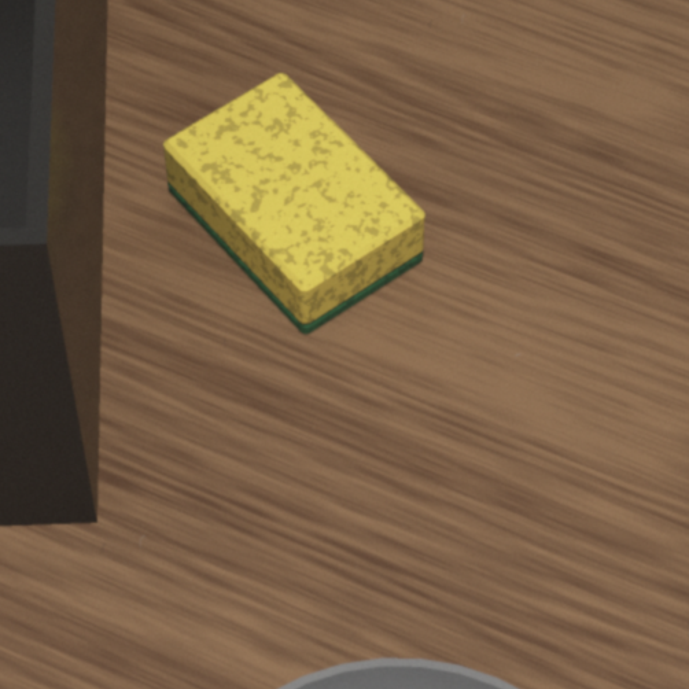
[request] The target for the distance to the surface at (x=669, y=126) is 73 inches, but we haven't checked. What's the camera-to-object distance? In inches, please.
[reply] Approximately 38.5 inches.
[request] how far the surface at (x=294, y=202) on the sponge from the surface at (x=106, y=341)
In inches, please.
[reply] Approximately 3.5 inches.
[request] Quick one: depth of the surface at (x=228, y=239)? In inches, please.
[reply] Approximately 36.7 inches.
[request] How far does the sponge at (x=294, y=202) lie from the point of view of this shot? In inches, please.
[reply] Approximately 36.1 inches.
